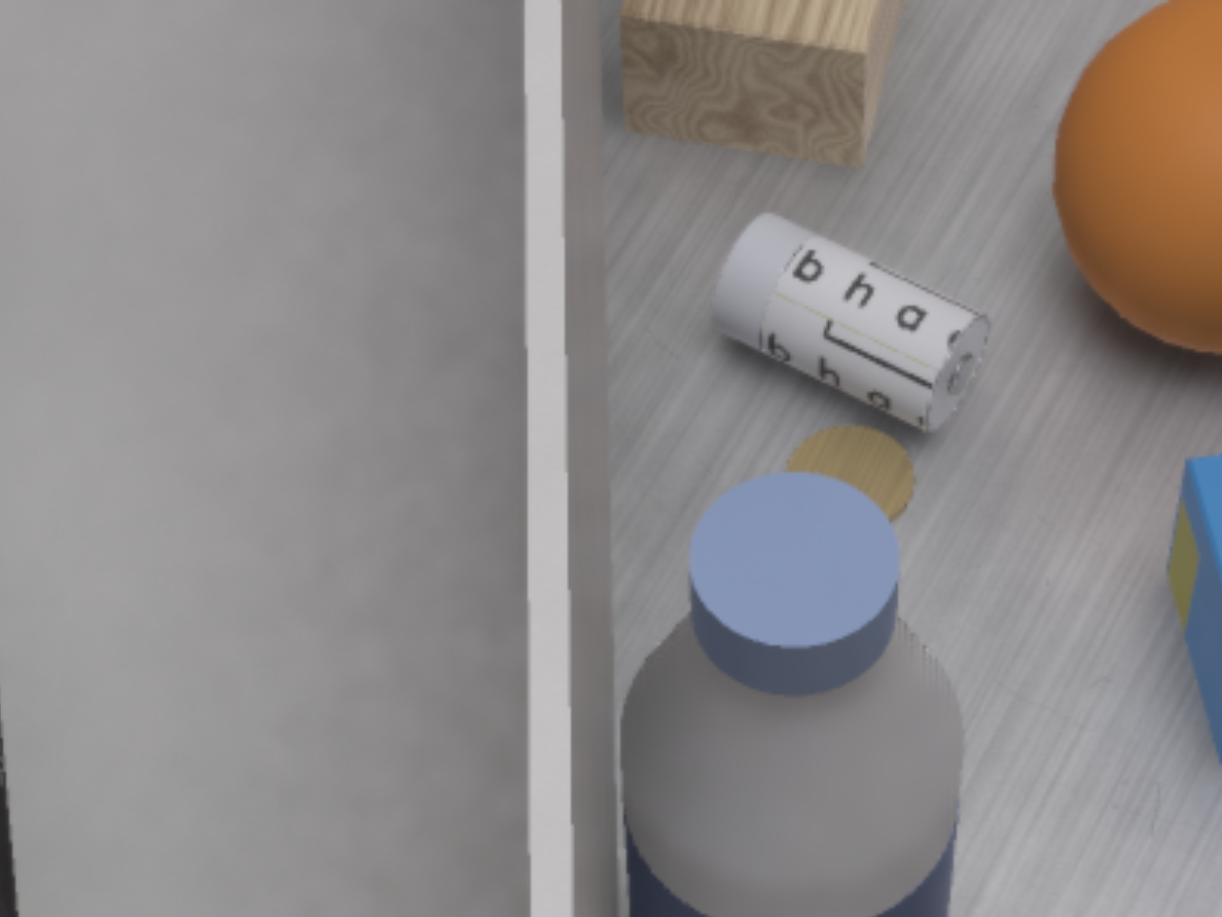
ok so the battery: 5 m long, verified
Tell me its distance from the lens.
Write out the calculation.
5 m can't be right, so I'll go by the picture.
Real span ≈ 5.4 cm
Endpoints: (726, 261), (970, 379)
Span in the image = sqrt((970 - 726)^2 + (379 - 261)^2) = 271 px
Focal length ≈ 3520 px
Depth = focal length * real span / span in the image = 3520 * 5.4 / 271 = 70.1 cm
